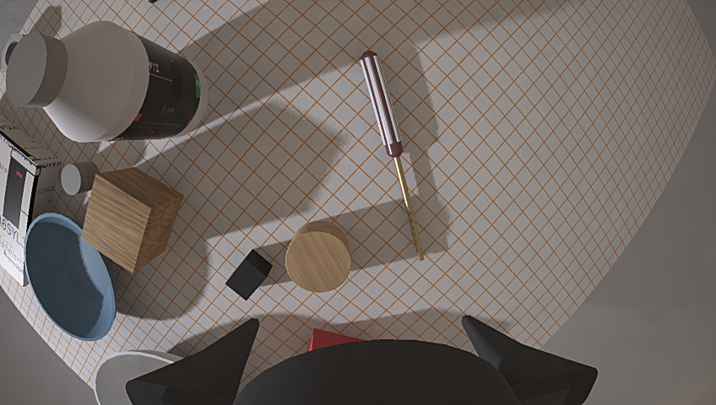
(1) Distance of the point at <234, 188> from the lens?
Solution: 23.3 cm.
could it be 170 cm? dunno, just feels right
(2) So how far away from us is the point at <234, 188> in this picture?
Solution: 23.3 cm.
